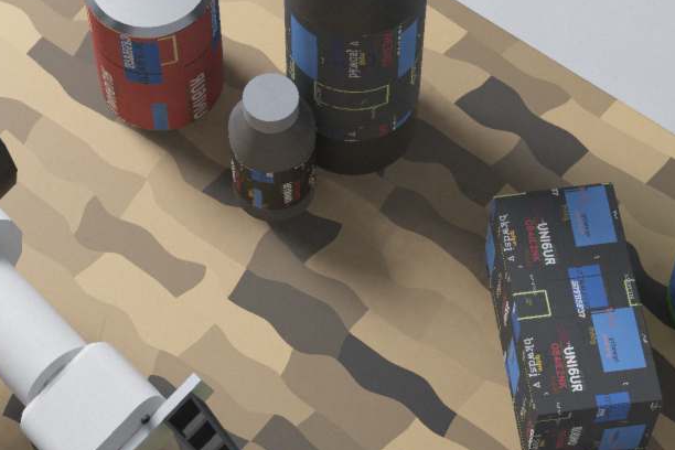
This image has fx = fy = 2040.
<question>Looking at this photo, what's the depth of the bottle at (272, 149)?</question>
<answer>1099 mm.</answer>
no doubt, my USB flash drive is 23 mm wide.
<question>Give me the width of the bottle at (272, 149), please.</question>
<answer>46 mm.</answer>
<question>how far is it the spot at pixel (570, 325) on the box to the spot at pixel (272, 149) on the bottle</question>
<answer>185 mm.</answer>
